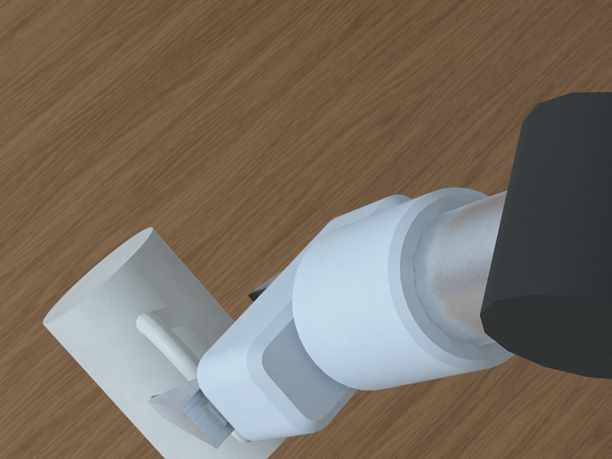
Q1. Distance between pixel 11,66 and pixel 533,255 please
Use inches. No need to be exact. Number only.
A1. 59

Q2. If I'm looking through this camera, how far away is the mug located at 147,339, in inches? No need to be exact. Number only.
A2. 28

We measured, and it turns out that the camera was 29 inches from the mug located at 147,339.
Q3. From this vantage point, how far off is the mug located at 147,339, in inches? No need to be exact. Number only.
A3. 29

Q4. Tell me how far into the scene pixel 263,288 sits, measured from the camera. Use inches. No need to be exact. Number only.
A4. 29

